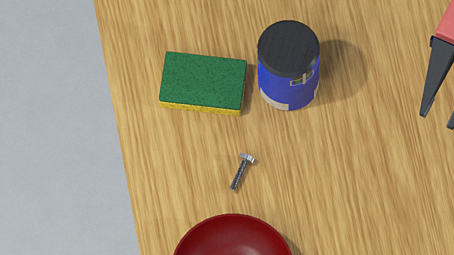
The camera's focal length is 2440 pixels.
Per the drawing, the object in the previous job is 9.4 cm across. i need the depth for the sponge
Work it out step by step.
Physical size ≈ 6.9 cm
Edges: (199, 111), (206, 56)
Size in pixels = √((206 − 199)² + (111 − 56)²) = 55 px
Distance = focal length × physical size ÷ size in pixels = 2440 × 6.9 ÷ 55 = 306.1 cm
